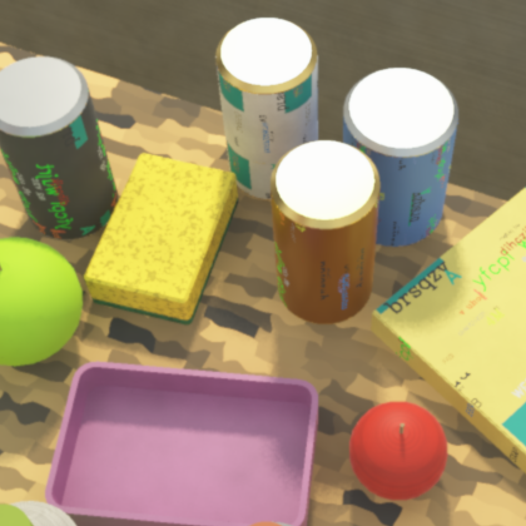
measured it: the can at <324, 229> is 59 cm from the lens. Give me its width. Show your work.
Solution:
Depth = 59.0 cm (from the question)
Edges: (273, 232), (376, 232)
Apparent size = 376 - 273 = 103 px
Focal length: about 1050 px
True size = depth * apparent size / focal length = 59.0 * 103 / 1050 = 5.8 cm
